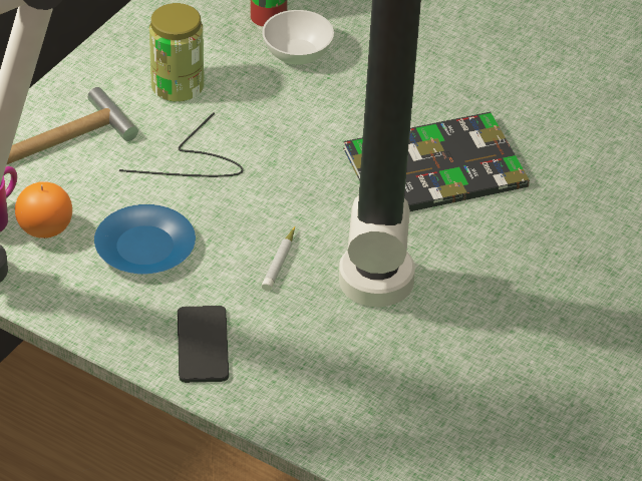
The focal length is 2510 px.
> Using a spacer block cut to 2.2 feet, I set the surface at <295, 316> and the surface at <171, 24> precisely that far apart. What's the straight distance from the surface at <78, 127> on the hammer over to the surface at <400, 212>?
2.4 feet
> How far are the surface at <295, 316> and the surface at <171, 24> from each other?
2.2 feet
